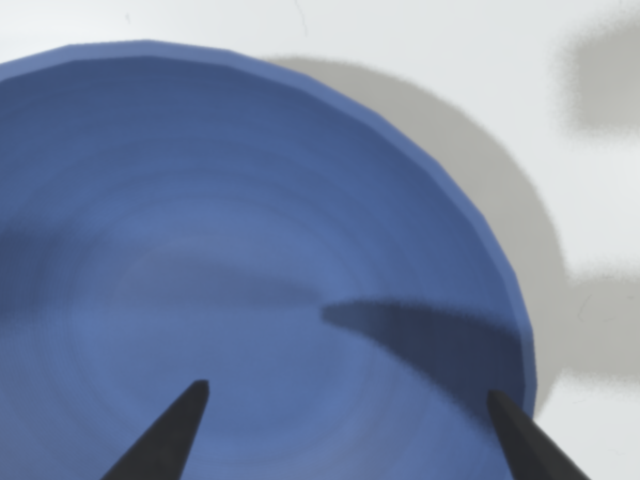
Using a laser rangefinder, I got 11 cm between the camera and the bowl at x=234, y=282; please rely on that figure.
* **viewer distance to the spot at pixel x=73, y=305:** 11.4 cm.
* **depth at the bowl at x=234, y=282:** 11 cm.
